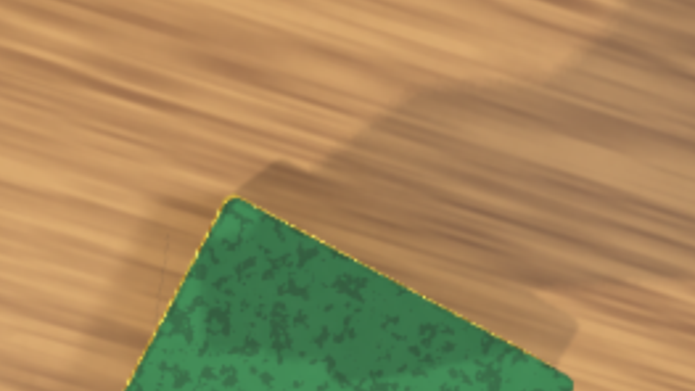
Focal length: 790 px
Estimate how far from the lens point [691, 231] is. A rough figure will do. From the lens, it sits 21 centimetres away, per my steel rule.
21 centimetres
